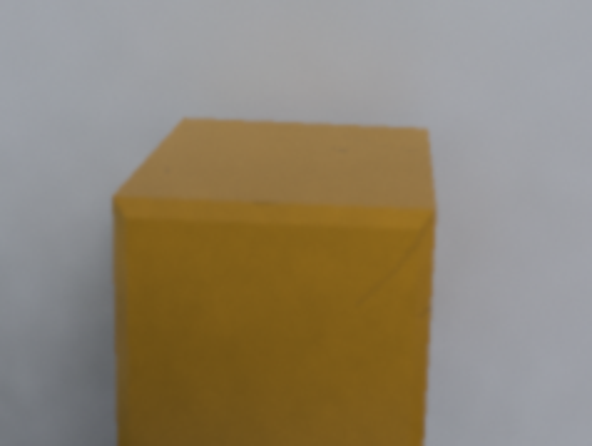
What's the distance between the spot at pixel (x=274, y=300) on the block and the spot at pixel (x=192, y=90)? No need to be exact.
4 centimeters.

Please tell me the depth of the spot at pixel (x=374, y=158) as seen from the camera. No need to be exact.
12 centimeters.

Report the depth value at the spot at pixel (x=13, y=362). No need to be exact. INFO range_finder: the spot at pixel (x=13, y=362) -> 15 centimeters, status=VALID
15 centimeters.

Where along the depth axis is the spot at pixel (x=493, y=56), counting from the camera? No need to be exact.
13 centimeters.

